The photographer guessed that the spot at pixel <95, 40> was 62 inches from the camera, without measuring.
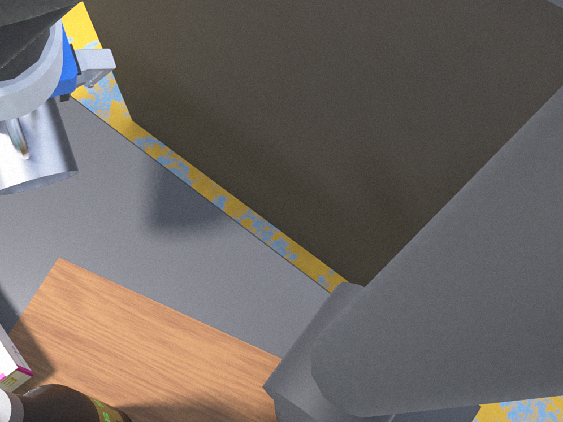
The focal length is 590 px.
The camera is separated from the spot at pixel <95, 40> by 75.3 inches.
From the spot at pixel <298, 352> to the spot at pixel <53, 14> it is 9.9 inches.
